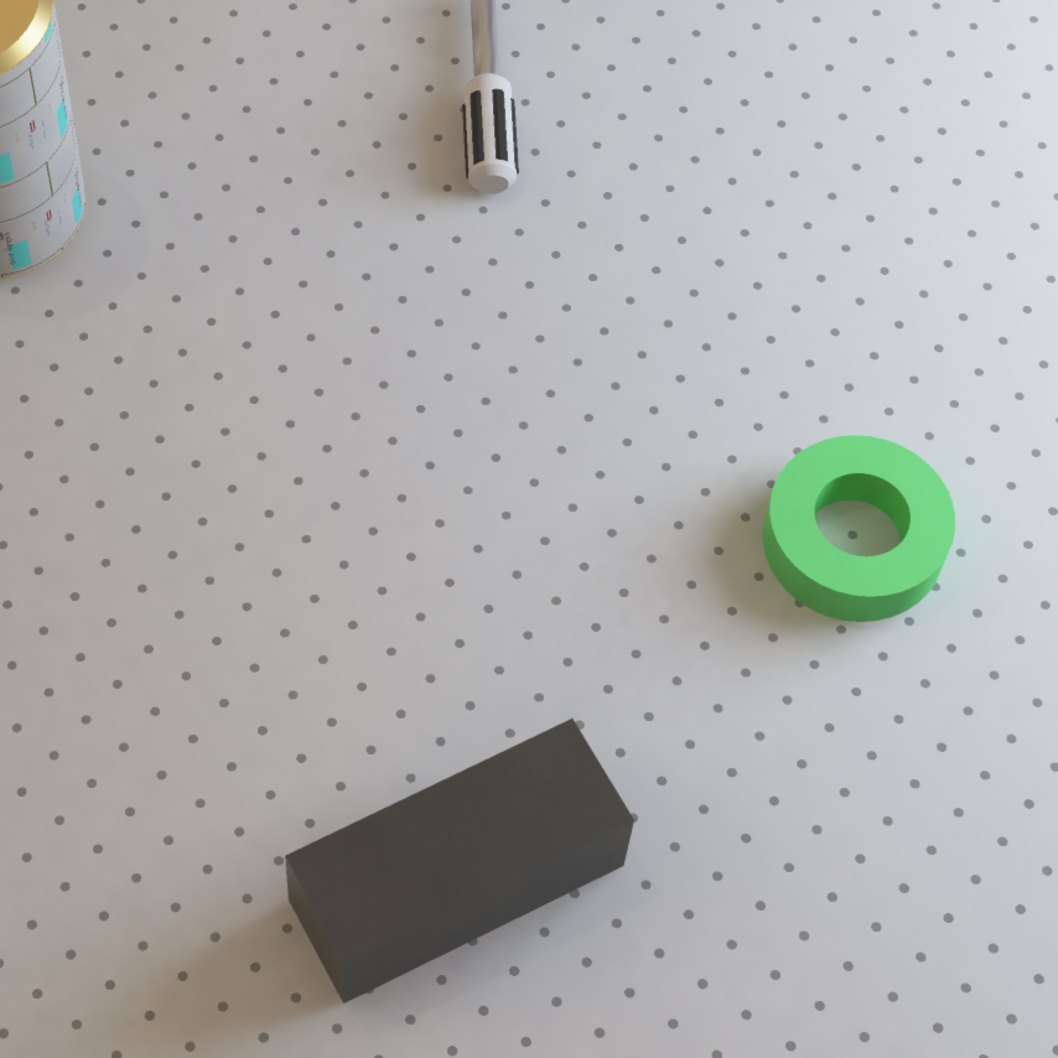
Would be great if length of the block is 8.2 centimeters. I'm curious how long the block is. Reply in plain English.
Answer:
close to 10.6 centimeters
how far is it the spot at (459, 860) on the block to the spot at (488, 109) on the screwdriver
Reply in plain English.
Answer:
That's roughly 30.4 centimeters.
